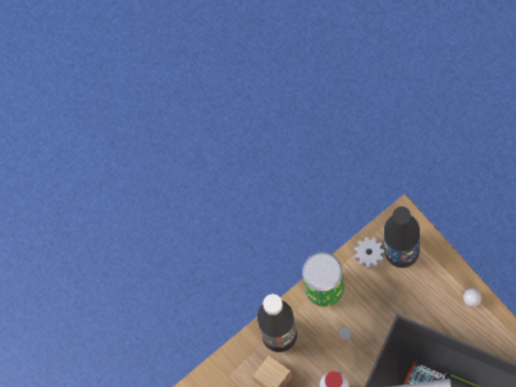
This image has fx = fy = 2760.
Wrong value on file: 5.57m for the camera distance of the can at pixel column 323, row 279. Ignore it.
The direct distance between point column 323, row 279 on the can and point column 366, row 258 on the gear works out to 0.14m.
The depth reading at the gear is 4.69m.
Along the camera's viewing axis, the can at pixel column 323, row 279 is 4.58m out.
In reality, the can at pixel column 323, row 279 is 0.06m wide.
